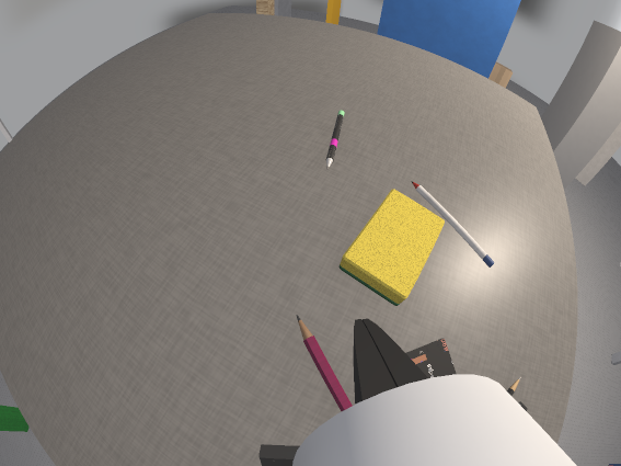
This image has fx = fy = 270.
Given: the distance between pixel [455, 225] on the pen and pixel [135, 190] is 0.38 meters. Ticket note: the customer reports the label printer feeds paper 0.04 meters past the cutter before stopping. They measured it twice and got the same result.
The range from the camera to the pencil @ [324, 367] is 0.19 meters.
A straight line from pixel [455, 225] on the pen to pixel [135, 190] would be 0.38 meters long.
